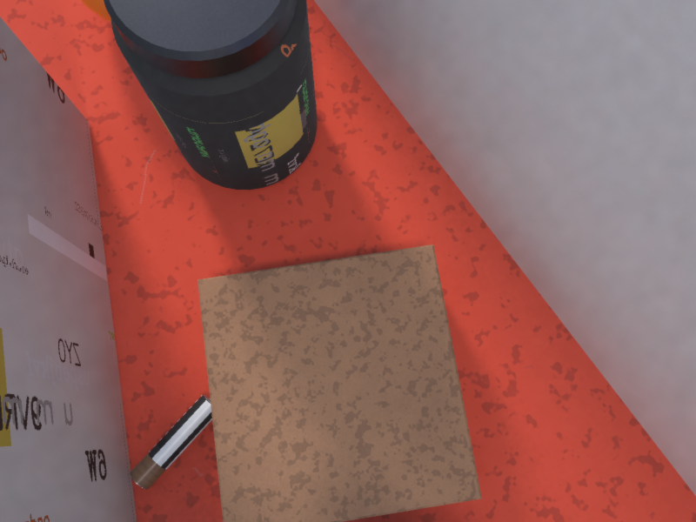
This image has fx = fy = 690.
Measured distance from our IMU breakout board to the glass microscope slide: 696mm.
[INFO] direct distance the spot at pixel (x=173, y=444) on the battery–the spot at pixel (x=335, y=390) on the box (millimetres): 76
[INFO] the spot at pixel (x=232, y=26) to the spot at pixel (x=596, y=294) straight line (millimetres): 164
